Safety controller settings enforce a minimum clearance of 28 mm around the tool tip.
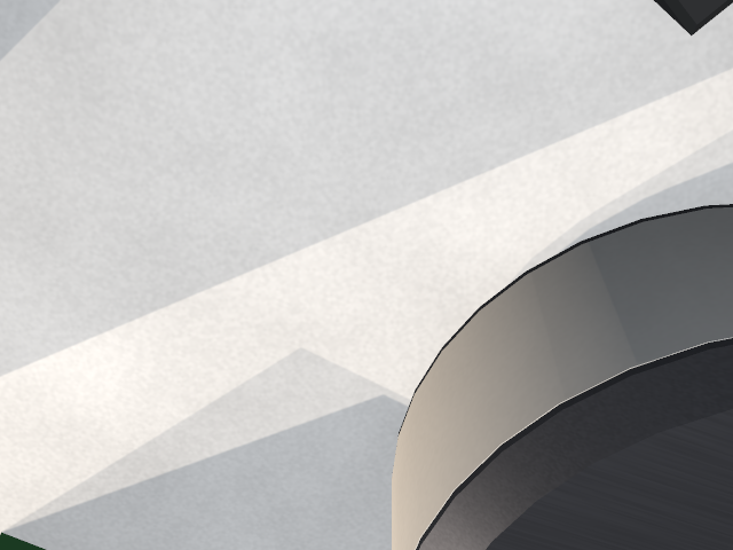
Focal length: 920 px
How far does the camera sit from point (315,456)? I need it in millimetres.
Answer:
131 mm
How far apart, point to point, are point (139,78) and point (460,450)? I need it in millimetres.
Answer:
54 mm
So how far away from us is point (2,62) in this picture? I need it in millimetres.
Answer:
104 mm
